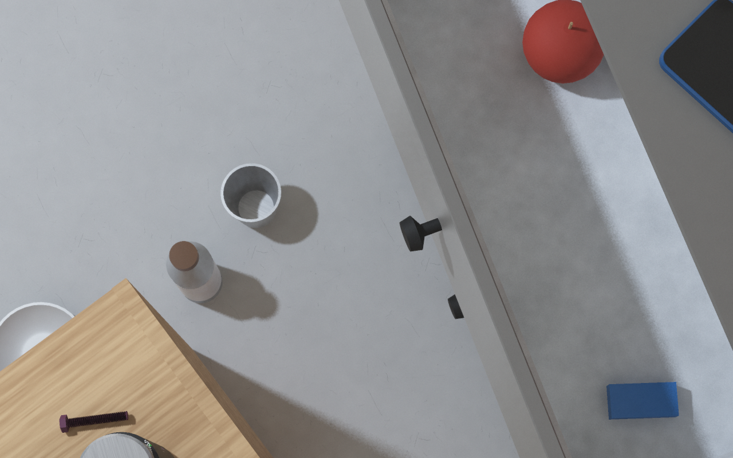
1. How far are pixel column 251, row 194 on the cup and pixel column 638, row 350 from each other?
~25.6 in.
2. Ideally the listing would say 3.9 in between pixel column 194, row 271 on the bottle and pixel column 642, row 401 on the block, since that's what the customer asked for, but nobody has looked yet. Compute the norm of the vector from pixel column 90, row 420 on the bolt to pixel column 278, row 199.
~19.1 in.
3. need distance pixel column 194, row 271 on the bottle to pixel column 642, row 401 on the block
~22.6 in.
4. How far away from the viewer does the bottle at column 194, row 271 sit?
~58.8 in.
